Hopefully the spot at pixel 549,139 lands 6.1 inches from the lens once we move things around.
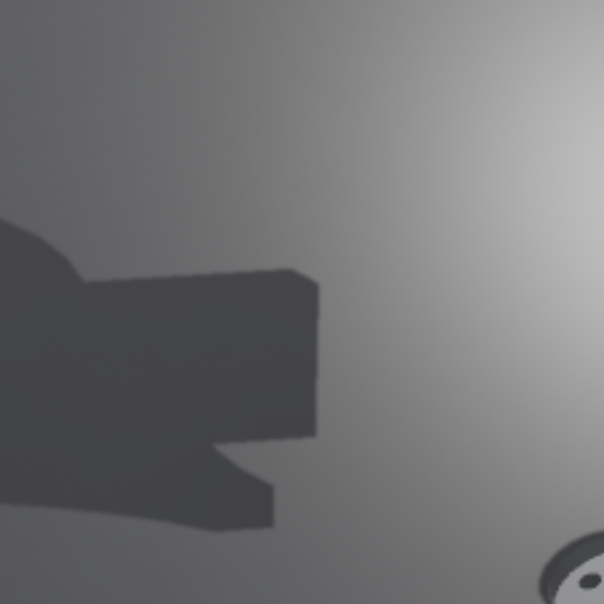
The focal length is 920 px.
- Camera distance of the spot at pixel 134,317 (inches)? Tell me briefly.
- The range from the camera to the spot at pixel 134,317 is 5 inches.
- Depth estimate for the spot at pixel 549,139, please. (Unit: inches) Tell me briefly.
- The camera is separated from the spot at pixel 549,139 by 4.7 inches.
